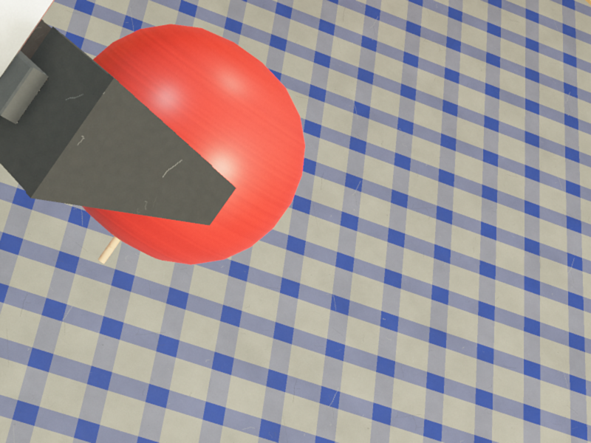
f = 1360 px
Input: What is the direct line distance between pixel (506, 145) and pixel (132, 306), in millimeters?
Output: 591
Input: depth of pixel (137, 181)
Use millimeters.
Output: 360
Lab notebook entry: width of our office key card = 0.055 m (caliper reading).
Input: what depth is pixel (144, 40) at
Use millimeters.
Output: 420
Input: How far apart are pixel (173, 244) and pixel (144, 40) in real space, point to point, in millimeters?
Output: 63
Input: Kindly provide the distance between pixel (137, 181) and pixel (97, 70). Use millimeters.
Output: 40
